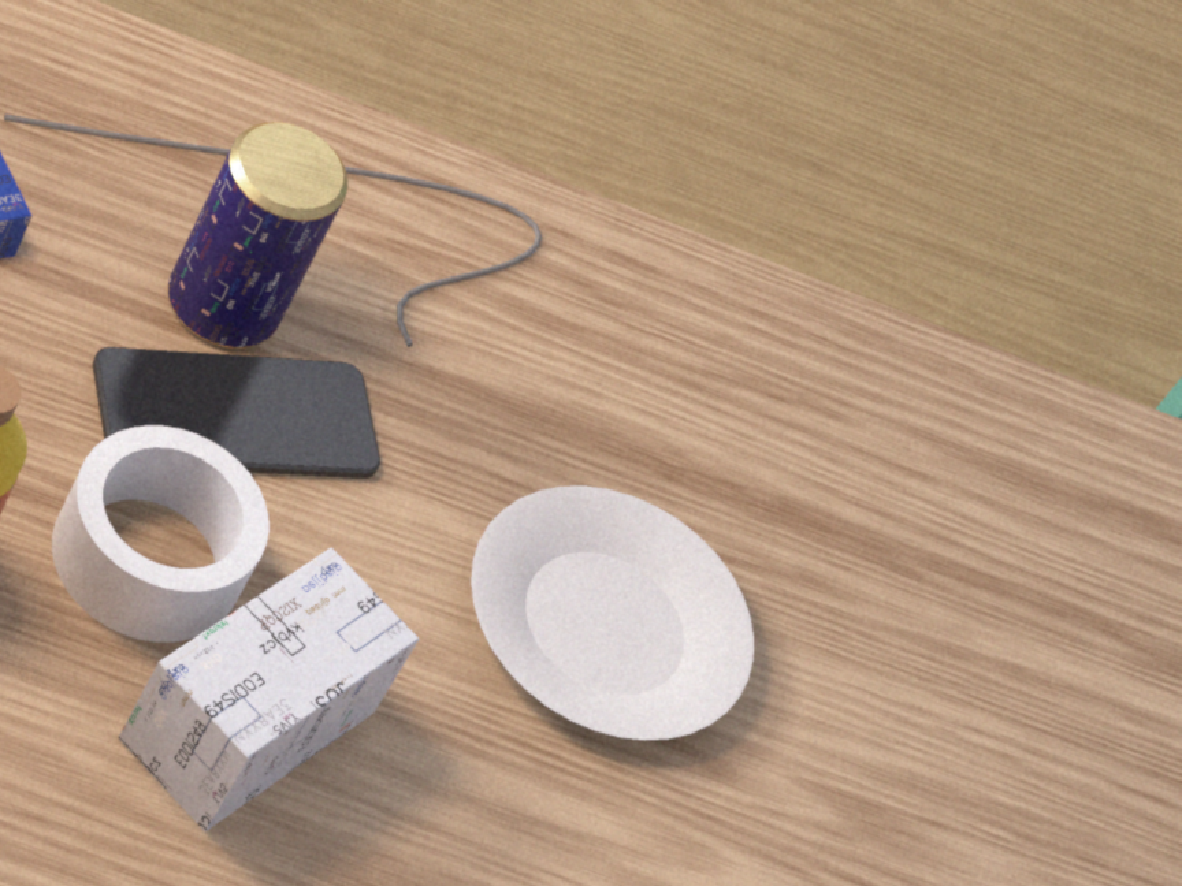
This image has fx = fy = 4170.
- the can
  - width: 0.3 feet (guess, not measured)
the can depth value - 7.2 feet
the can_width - 0.2 feet
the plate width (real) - 0.5 feet
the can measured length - 0.4 feet
